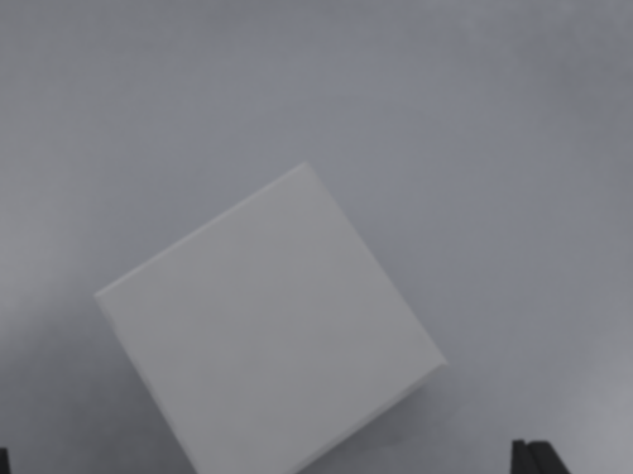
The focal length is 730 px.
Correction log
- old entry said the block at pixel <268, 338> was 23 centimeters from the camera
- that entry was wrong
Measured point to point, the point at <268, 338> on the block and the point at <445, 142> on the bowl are 6 centimeters apart.
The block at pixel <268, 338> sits 10 centimeters from the camera.
